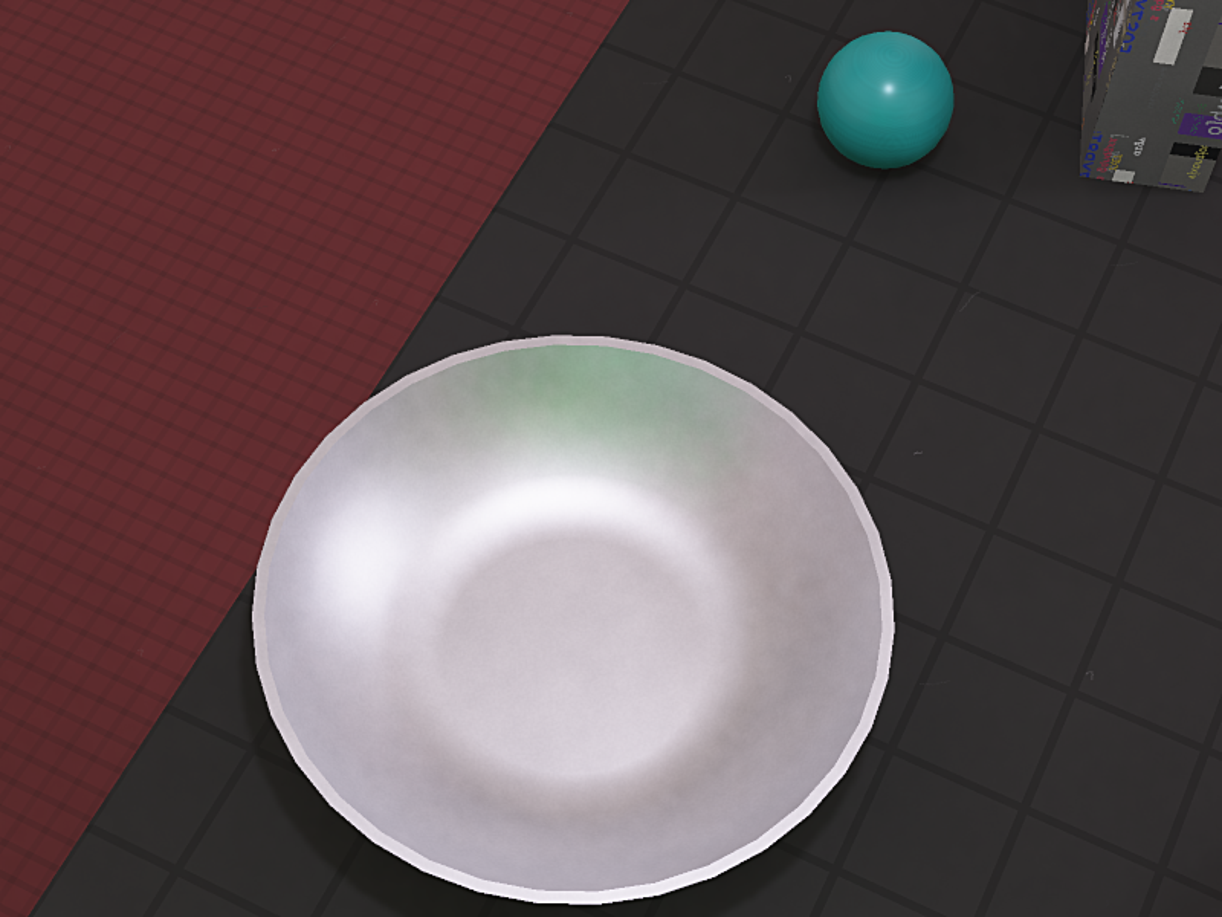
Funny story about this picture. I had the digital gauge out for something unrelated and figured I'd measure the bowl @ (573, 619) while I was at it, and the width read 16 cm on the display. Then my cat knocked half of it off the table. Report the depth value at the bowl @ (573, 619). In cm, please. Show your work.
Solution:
Physical size ~ 16.0 cm, as given
Opposite edges: (252, 610), (894, 628)
Apparent size = sqrt((894 - 252)**2 + (628 - 610)**2) = 642 px
Focal length ~ 2210 px
Depth = focal length * physical size / apparent size = 2210 * 16.0 / 642 = 55.1 cm
